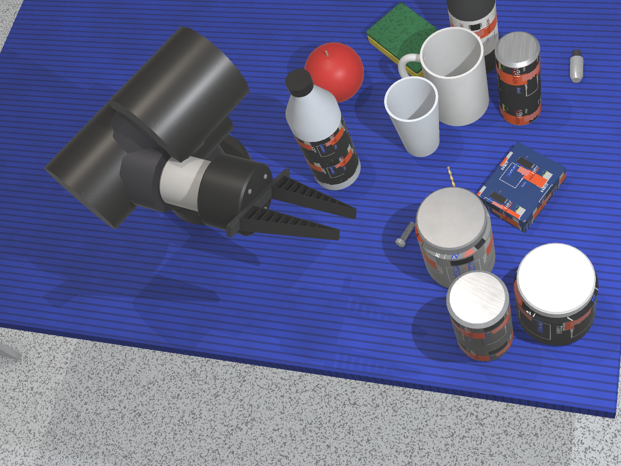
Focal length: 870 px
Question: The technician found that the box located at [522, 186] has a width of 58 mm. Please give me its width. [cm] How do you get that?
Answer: Physical size = 5.8 cm (as stated)
No estimate is needed, so the answer is 5.8 cm.
